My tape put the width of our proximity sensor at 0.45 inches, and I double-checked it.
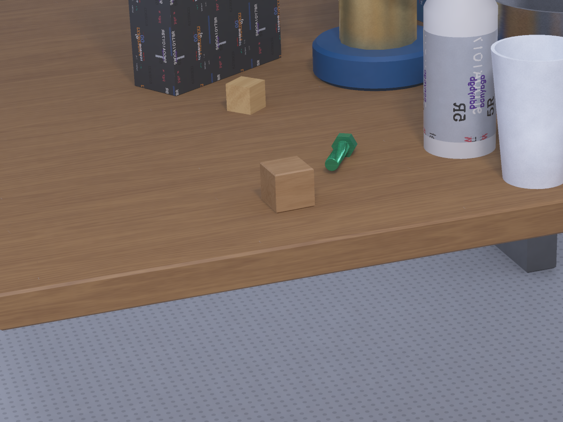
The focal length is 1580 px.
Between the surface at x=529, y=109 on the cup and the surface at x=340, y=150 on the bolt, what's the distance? approximately 7 inches
